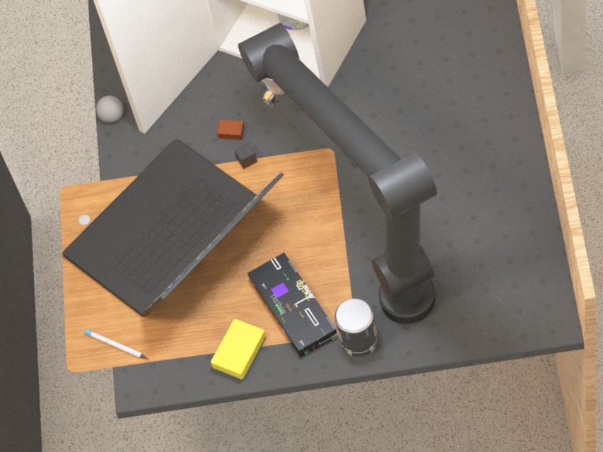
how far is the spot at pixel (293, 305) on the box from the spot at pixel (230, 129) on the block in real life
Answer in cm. 44
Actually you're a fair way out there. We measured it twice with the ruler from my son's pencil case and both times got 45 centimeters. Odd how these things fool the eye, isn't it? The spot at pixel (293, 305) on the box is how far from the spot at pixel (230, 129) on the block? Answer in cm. 45
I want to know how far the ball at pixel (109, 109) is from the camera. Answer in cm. 438
